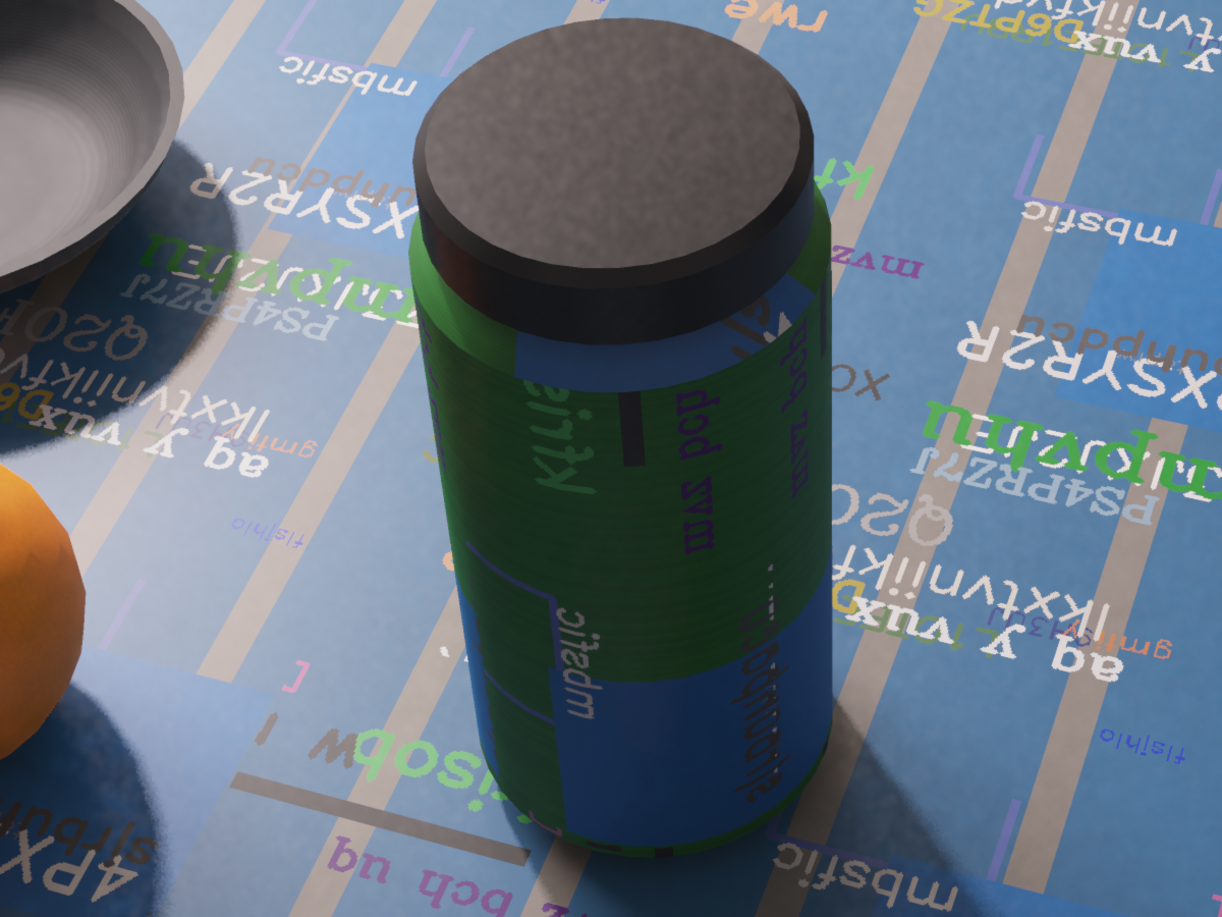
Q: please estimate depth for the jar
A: approx. 16.6 inches
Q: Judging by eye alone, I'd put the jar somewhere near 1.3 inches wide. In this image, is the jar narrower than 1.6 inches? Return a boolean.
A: false
